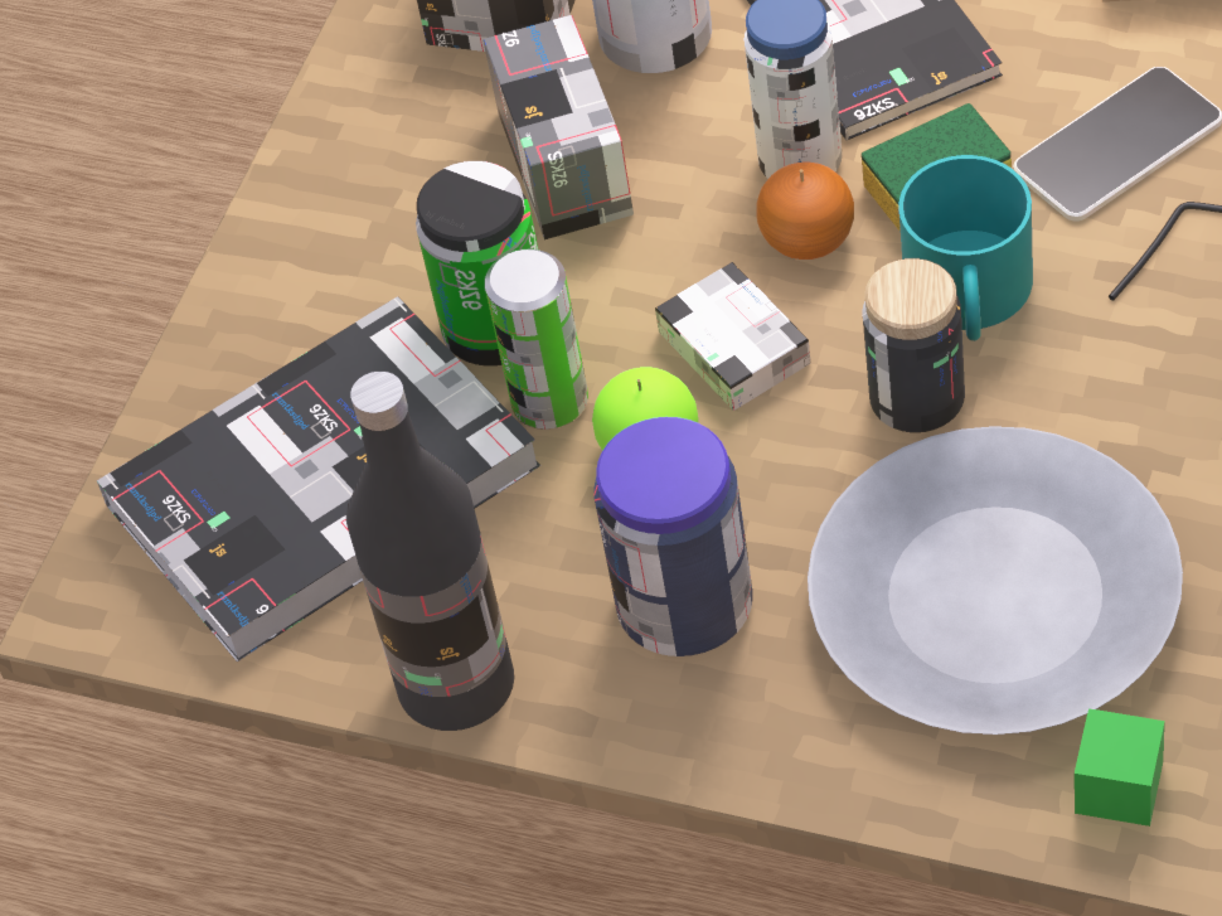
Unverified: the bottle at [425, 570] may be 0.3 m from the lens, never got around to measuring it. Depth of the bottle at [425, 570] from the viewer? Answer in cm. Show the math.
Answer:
Physical size ≈ 7.4 cm
Endpoints: (359, 565), (480, 535)
Apparent size = √((480 - 359)² + (565 - 535)²) = 125 px
Focal length ≈ 3350 px
Distance from the camera = focal length × physical size / apparent size = 3350 × 7.4 / 125 = 198.3 cm
